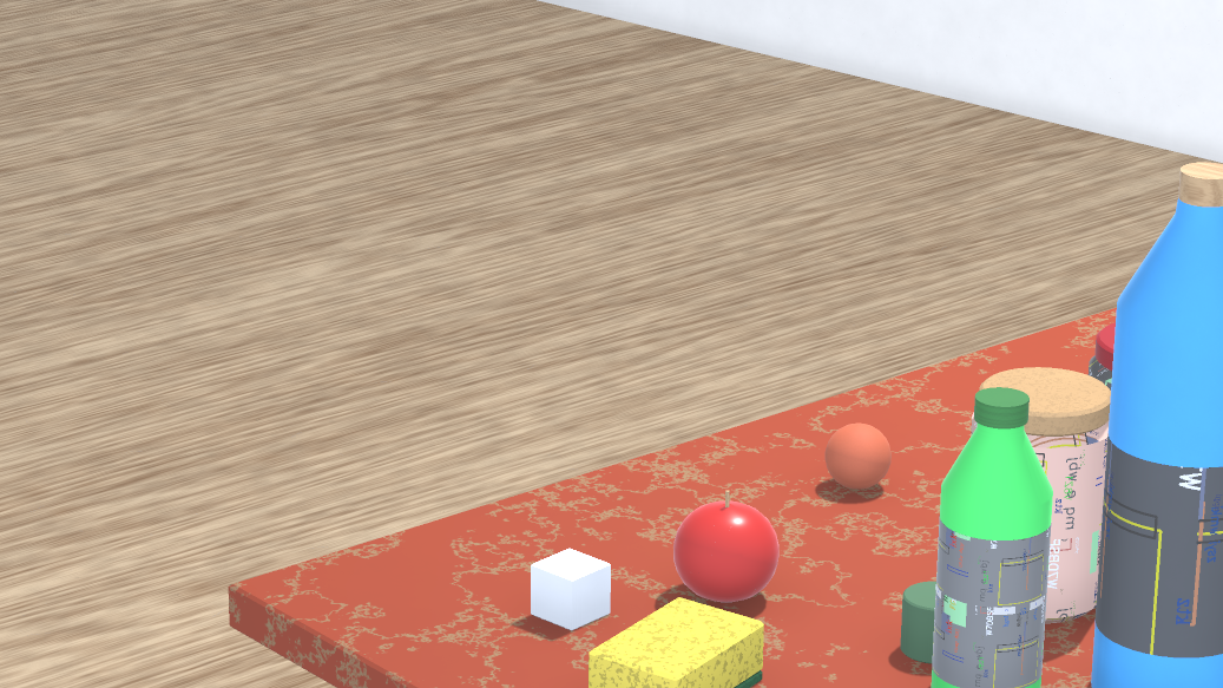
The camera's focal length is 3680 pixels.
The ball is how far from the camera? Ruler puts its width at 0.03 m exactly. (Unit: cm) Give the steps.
Real size ~ 3.0 cm (as stated)
Edges: (826, 456), (891, 456)
Size in pixels = 891 - 826 = 65 px
Depth = focal length * real size / size in pixels = 3680 * 3.0 / 65 = 169.8 cm
